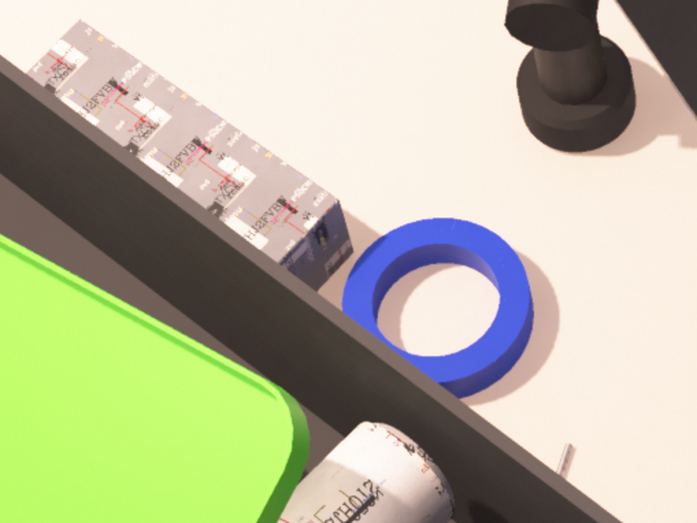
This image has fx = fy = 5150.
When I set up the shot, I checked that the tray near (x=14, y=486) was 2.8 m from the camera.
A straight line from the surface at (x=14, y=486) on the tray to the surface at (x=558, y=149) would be 0.45 m long.
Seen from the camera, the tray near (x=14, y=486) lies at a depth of 2.8 m.
